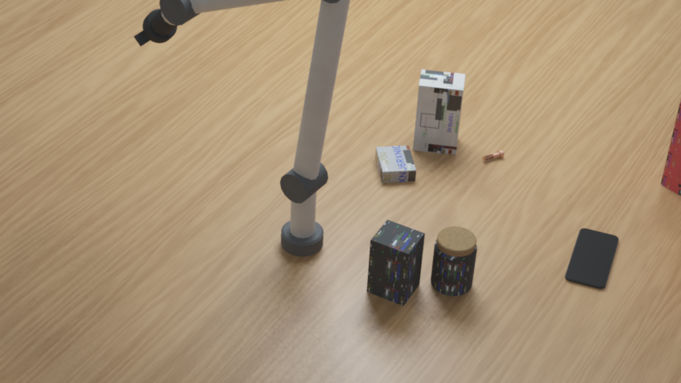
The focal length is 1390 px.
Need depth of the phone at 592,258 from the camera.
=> Around 2.64 metres
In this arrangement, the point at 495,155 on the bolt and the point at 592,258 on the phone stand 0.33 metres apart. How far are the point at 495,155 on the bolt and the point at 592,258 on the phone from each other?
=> 0.33 metres
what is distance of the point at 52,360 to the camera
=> Around 2.24 metres
